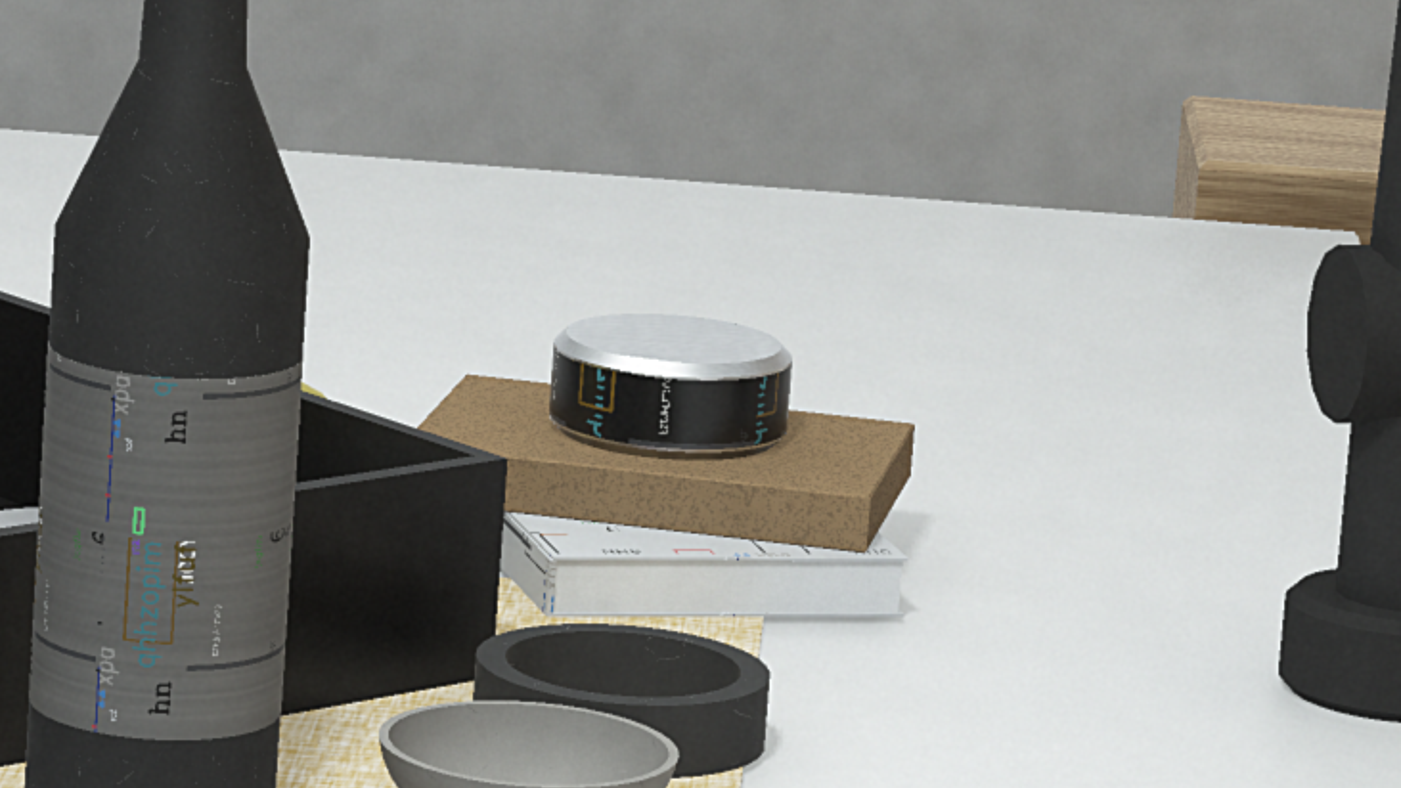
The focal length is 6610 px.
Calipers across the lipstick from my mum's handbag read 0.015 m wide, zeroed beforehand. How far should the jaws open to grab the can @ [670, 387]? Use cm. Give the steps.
Distance from the camera ≈ 233.4 cm
Endpoints: (553, 377), (789, 396)
Size in pixels = √((789 − 553)² + (396 − 377)²) = 237 px
True size = distance from the camera × size in pixels / focal length = 233.4 × 237 / 6610 = 8.4 cm
